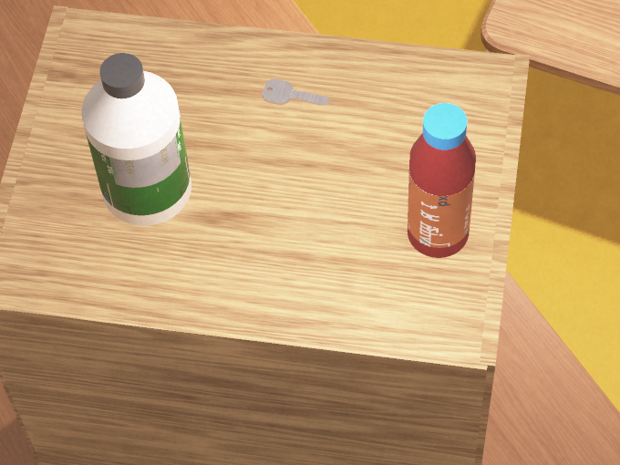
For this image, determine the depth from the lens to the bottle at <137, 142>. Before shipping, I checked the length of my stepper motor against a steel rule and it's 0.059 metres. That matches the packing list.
About 1.166 metres
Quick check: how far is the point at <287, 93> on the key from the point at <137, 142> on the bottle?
About 0.186 metres
